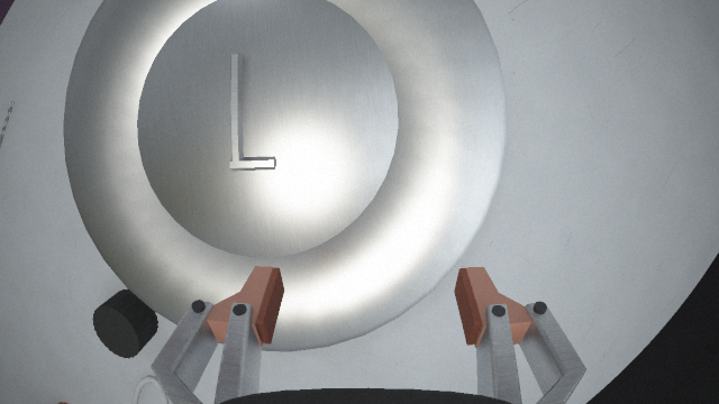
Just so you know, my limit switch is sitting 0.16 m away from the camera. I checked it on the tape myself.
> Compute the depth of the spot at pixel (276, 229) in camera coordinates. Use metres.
0.18 meters
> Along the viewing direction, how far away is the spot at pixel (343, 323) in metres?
0.18 meters
